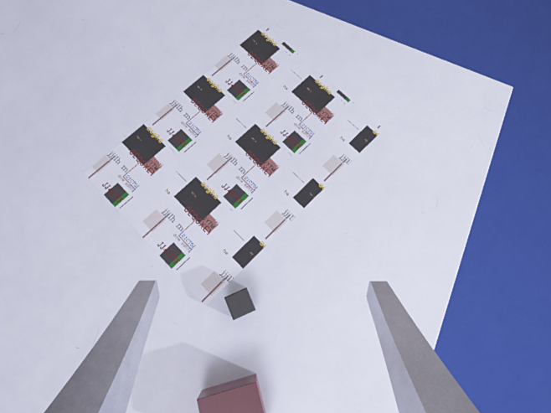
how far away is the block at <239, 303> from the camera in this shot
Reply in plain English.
The block at <239, 303> sits 36.8 centimeters from the camera.
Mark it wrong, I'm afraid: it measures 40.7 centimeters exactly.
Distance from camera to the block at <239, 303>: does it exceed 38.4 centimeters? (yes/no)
yes
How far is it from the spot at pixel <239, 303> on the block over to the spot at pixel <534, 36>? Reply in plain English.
A straight line from the spot at pixel <239, 303> on the block to the spot at pixel <534, 36> would be 211.4 centimeters long.
